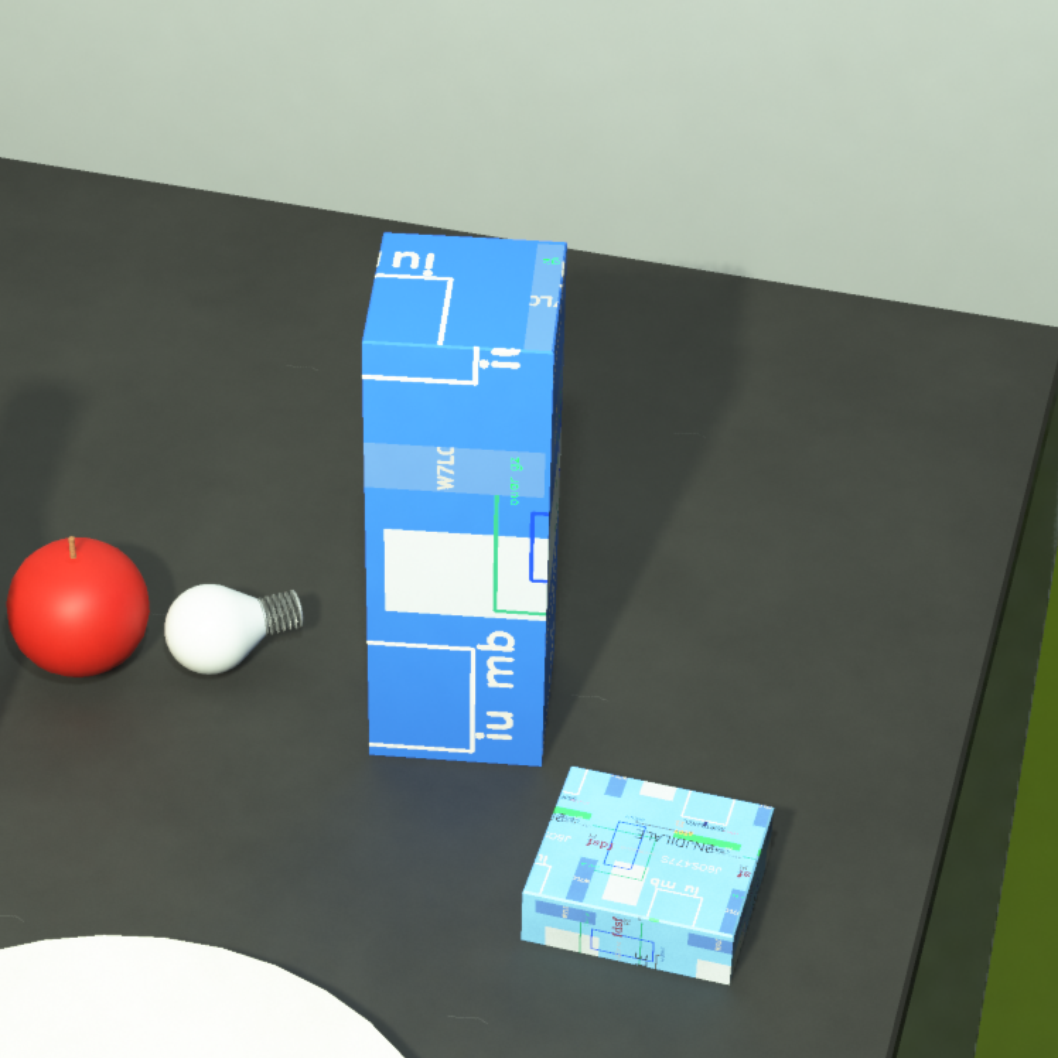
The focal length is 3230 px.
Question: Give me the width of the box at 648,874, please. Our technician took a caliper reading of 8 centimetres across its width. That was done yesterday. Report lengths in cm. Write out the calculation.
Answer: Actual span ~ 8.0 cm (your figure)
So the width is 8.0 cm.
